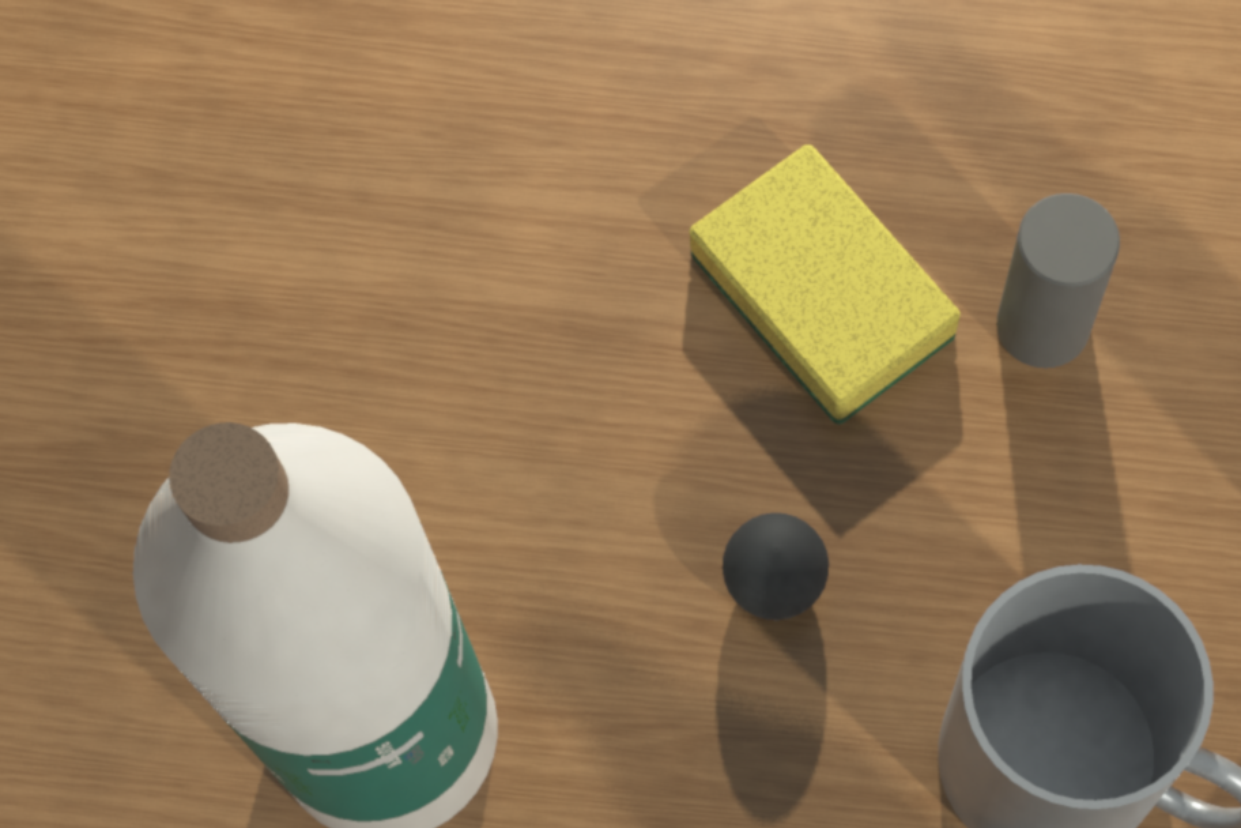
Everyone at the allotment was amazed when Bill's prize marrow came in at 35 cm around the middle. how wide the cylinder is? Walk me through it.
Depth ≈ 92.8 cm
Edge pixels: (1008, 268), (1104, 292)
Apparent size = √((1104 − 1008)² + (292 − 268)²) = 99 px
Focal length ≈ 2370 px
Actual size = depth × apparent size / focal length = 92.8 × 99 / 2370 = 3.9 cm
